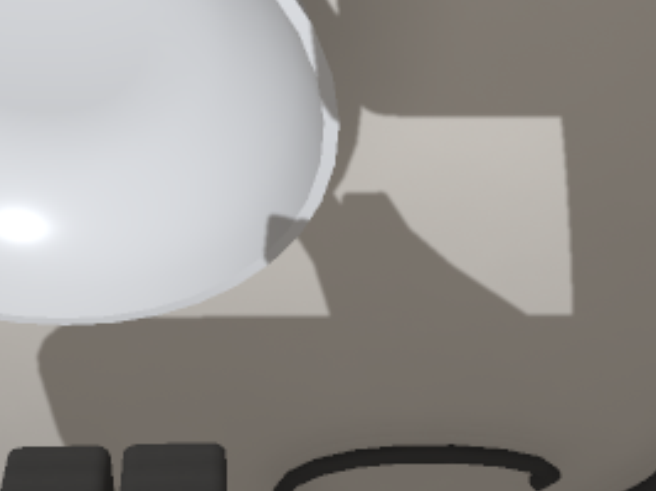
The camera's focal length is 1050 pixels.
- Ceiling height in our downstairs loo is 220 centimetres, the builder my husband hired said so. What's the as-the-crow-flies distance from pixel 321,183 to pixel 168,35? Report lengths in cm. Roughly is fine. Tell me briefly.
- They're about 5 centimetres apart.
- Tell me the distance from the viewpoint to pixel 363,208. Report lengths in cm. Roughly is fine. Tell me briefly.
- It's about 29 centimetres away.
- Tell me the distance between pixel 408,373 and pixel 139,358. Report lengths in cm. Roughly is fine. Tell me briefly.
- About 9 centimetres, straight-line.
